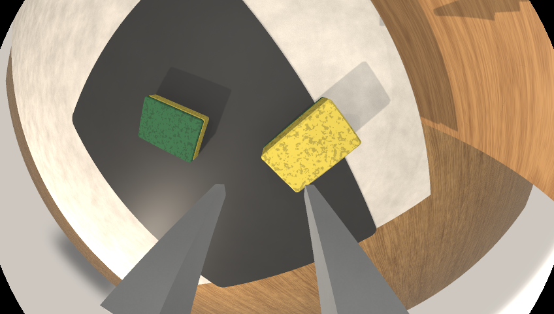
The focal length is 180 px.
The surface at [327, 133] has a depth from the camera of 19 centimetres.
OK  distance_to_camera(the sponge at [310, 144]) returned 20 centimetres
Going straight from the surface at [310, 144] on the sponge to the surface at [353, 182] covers 11 centimetres.
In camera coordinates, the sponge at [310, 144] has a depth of 20 centimetres.
